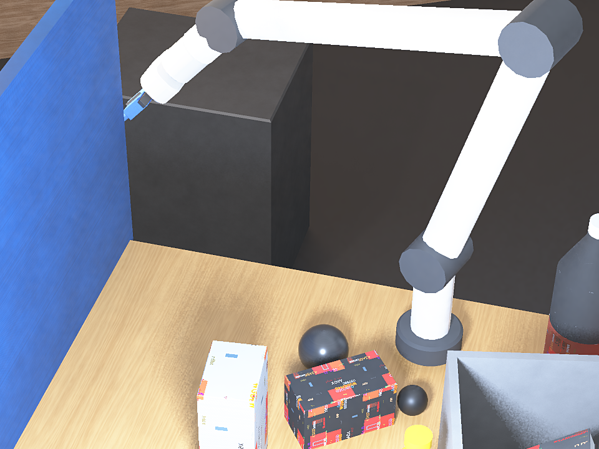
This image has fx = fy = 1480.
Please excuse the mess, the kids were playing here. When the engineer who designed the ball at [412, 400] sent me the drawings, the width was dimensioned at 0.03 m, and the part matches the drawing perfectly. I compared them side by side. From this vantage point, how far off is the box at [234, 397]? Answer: Approx. 1.3 m.
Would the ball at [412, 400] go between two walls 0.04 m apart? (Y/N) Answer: Y.
